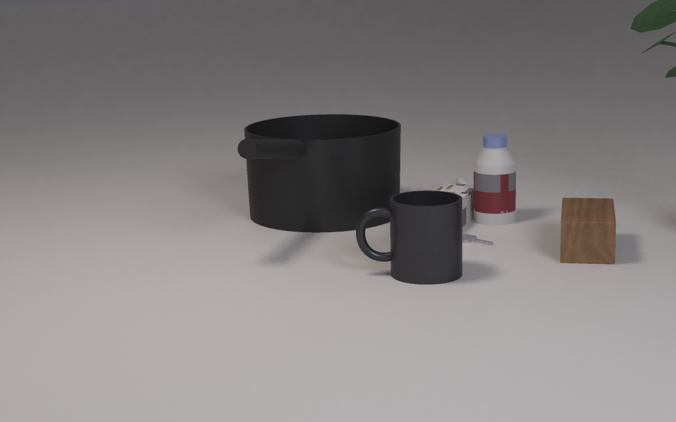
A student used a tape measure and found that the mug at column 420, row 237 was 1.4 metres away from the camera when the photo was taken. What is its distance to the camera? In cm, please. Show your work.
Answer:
Depth = 140.0 cm (given)
Answer: 140.0 cm
